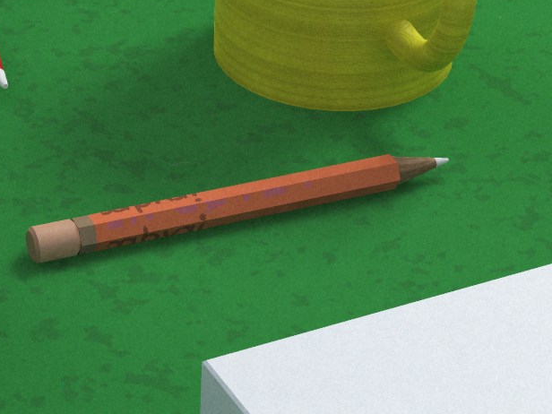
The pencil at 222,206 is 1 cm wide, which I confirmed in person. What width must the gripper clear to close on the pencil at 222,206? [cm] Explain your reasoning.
Physical size = 1.0 cm (as stated)
No estimate is needed, so the answer is 1.0 cm.
